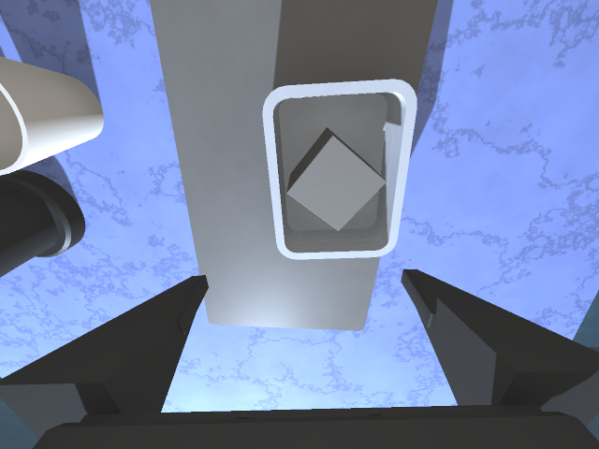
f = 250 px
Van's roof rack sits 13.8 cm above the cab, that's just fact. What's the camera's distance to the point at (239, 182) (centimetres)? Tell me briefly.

About 23.8 cm.

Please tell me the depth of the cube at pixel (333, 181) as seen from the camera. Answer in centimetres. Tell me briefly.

Roughly 17.8 cm from the viewpoint.

